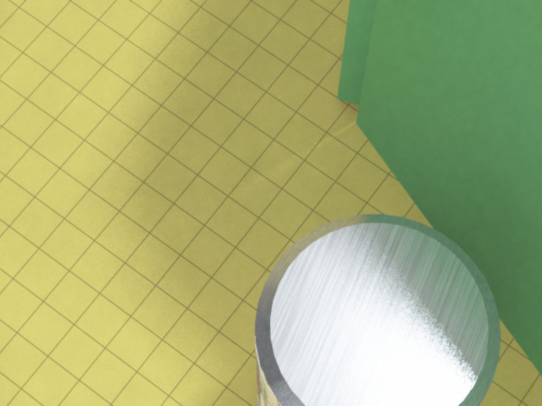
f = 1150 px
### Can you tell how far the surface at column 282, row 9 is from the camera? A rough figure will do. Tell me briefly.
The range from the camera to the surface at column 282, row 9 is 19 inches.

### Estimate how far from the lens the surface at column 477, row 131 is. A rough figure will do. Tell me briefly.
Measured from the camera, the surface at column 477, row 131 is 14 inches away.

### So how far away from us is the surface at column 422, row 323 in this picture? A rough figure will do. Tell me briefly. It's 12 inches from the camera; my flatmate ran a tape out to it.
The depth of the surface at column 422, row 323 is 12 inches.

